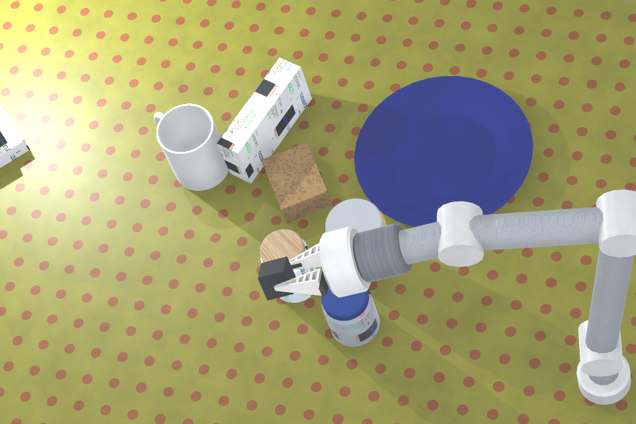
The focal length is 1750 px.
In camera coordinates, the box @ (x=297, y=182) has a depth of 2.58 m.
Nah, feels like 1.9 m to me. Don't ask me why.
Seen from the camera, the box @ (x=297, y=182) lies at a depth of 2.58 m.
